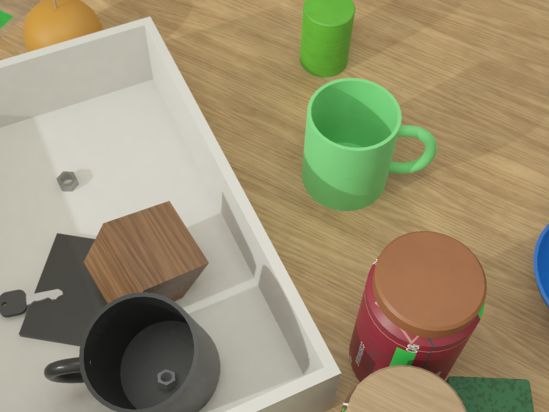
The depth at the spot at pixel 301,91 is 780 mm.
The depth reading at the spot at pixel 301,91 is 780 mm.
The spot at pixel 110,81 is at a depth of 757 mm.
